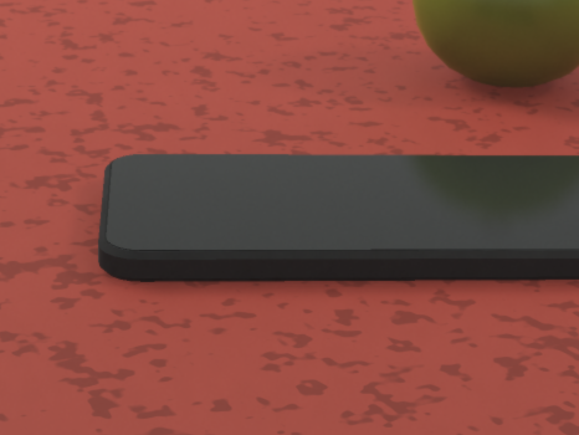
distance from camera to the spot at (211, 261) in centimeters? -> 41.7 cm or so.
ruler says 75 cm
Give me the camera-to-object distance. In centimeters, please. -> 75 cm from the camera.
